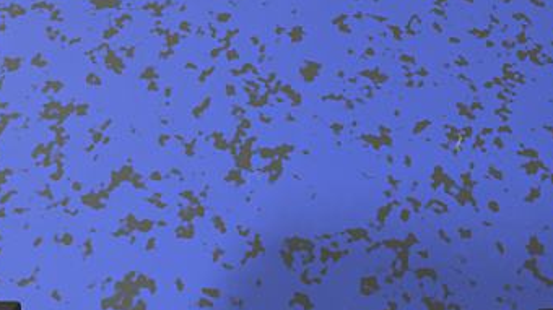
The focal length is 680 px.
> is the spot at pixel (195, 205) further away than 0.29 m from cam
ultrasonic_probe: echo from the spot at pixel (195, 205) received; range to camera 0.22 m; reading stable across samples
Nope
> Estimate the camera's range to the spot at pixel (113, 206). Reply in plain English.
The range from the camera to the spot at pixel (113, 206) is 0.218 m.
